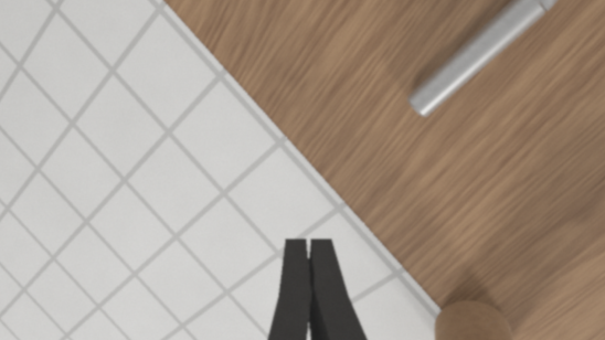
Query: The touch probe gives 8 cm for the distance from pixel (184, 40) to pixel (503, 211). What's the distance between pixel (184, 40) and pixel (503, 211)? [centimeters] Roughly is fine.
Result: 8 cm
